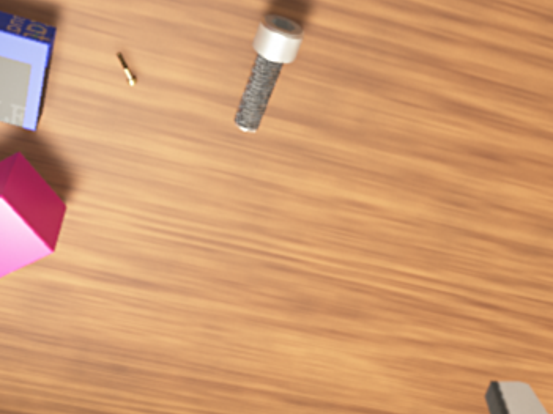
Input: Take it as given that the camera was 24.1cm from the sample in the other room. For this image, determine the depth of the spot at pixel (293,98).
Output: 43.9cm
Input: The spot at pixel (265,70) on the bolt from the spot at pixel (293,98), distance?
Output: 3.8cm
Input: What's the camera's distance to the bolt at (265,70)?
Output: 40.6cm
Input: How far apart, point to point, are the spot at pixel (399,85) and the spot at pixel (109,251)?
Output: 22.1cm
